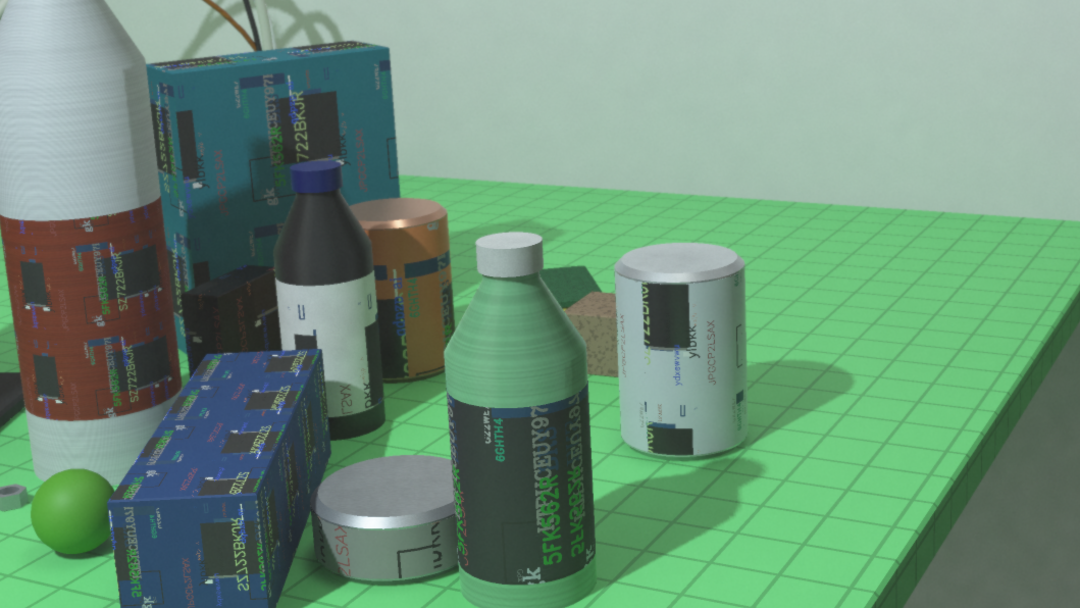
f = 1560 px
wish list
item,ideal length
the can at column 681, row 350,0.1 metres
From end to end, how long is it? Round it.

Approximately 0.12 metres.

